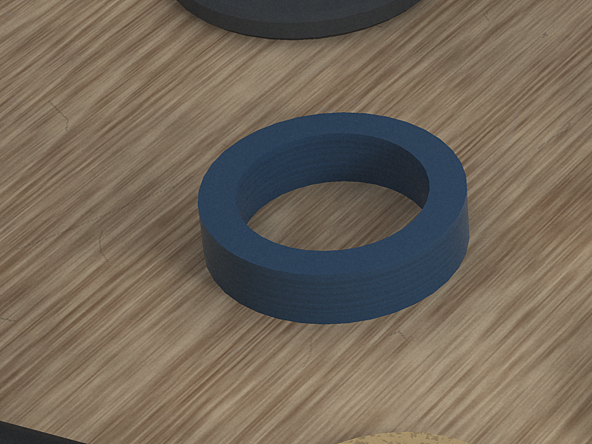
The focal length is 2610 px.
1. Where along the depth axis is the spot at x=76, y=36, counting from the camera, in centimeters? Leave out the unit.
116.1
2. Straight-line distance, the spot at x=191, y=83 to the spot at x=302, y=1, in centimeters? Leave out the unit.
6.4
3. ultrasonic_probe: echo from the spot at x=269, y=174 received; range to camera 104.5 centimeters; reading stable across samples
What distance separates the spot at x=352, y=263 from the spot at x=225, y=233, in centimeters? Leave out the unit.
5.4
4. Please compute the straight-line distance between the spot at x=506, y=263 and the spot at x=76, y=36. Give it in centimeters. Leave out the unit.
25.4
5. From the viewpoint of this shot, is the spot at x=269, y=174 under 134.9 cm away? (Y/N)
Y
